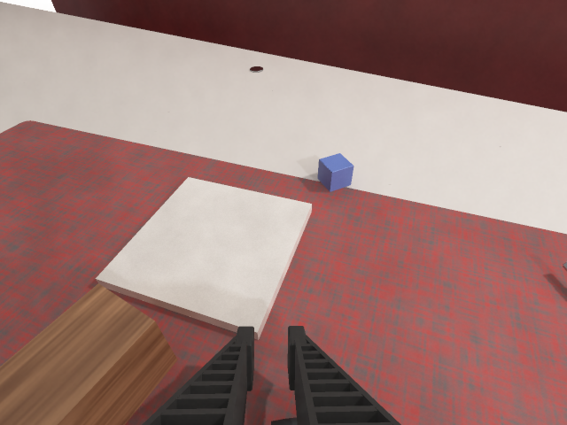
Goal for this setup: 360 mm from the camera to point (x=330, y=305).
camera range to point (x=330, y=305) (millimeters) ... 186
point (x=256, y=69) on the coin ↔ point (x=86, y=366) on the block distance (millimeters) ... 420
